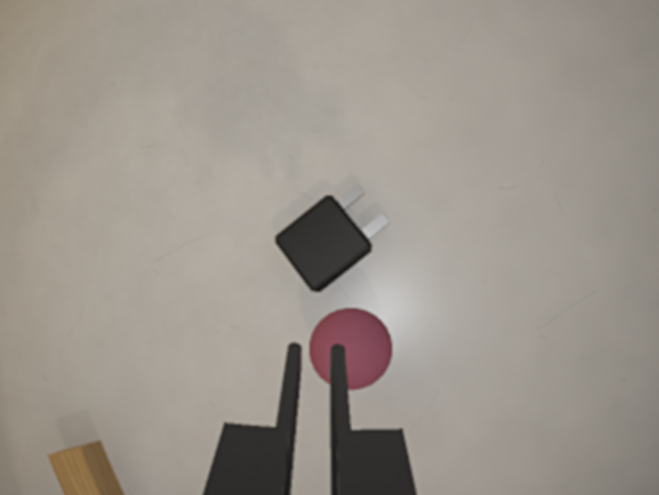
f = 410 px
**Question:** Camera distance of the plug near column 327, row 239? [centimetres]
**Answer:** 22 centimetres

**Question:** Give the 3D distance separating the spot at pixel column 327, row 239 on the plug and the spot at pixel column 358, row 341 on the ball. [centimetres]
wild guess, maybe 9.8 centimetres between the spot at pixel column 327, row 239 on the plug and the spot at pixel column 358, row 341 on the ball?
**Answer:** 6.2 centimetres

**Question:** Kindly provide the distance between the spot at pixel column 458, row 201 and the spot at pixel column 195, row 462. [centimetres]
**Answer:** 22.9 centimetres

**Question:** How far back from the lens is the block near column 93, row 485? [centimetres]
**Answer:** 21.1 centimetres

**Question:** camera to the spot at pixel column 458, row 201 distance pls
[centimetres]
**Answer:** 22.7 centimetres

